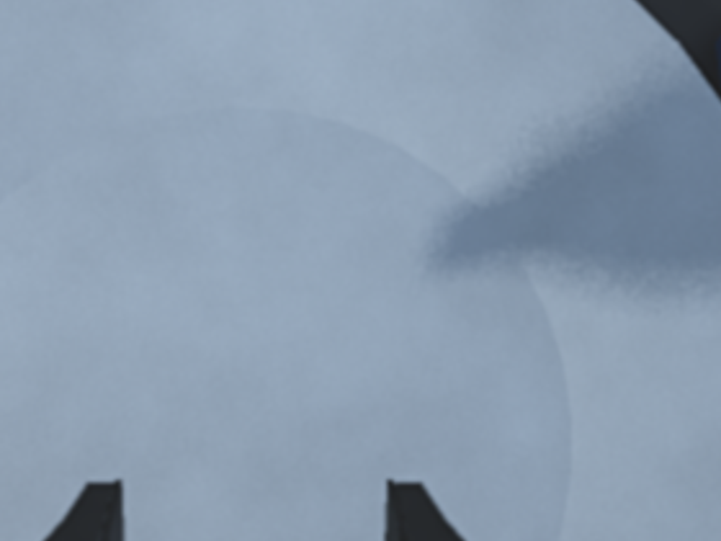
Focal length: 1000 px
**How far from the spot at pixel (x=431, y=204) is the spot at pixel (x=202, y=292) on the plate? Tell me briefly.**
I get 55 millimeters.

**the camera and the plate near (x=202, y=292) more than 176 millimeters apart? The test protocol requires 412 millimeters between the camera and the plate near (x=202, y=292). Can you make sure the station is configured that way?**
yes

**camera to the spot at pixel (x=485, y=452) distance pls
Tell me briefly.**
Estimated at 232 millimeters.

